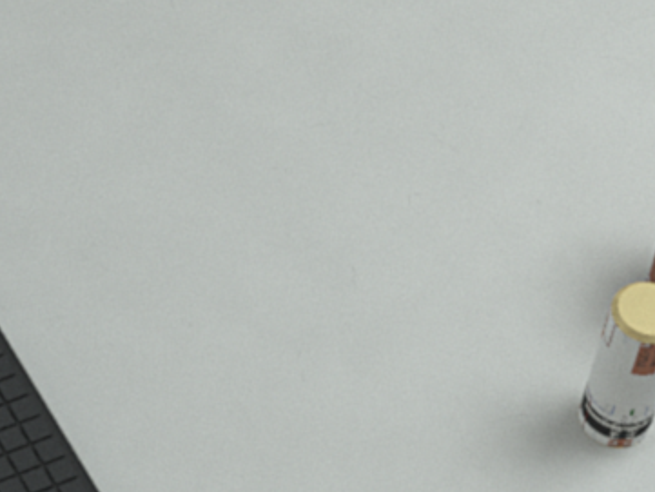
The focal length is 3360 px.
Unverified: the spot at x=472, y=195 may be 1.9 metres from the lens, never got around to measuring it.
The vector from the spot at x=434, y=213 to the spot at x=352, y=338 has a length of 0.14 metres.
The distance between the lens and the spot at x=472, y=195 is 2.53 metres.
